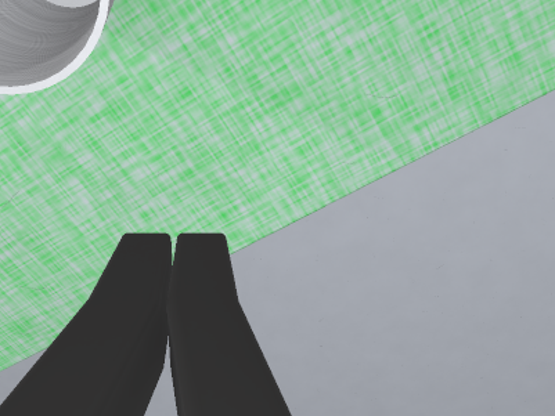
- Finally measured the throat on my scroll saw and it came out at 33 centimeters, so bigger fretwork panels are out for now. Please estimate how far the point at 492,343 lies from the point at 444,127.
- 115.9 centimeters
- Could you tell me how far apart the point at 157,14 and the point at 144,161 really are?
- 8.5 centimeters
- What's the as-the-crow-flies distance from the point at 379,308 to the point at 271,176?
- 101.5 centimeters
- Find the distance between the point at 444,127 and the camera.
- 33 centimeters
